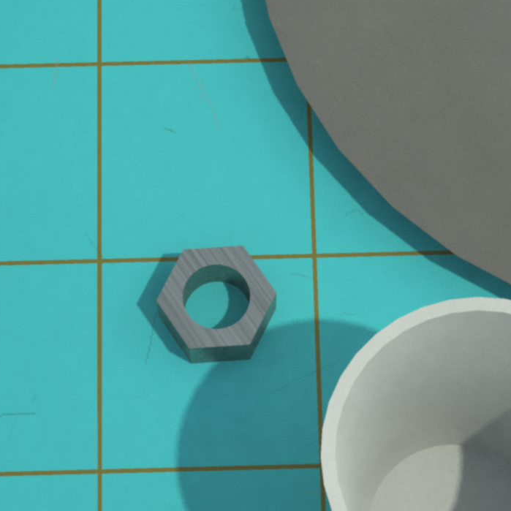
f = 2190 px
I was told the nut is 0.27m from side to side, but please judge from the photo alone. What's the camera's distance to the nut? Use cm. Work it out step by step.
Physical size ≈ 2.9 cm
Edges: (157, 308), (276, 300)
Apparent size = √((276 − 157)² + (308 − 300)²) = 119 px
Distance from the camera = focal length × physical size ÷ apparent size = 2190 × 2.9 ÷ 119 = 53.4 cm
